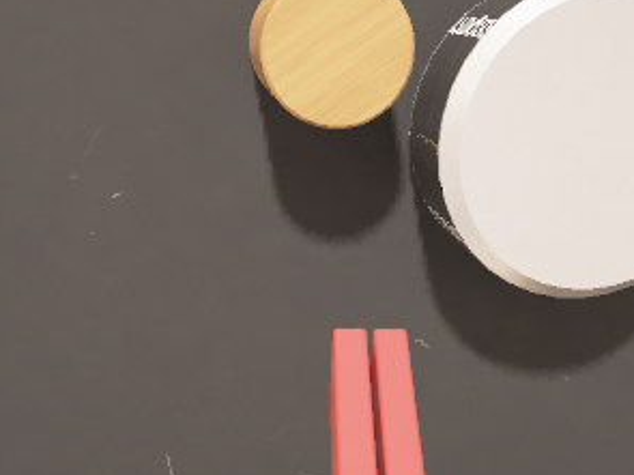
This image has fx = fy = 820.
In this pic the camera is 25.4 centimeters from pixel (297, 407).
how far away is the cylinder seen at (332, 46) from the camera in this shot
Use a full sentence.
Seen from the camera, the cylinder seen at (332, 46) lies at a depth of 19.1 centimeters.

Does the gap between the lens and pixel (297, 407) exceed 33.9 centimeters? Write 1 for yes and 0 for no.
0

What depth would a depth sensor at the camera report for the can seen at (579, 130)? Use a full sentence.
Along the camera's viewing axis, the can seen at (579, 130) is 20.6 centimeters out.

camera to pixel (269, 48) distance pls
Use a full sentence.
Measured from the camera, pixel (269, 48) is 18.9 centimeters away.

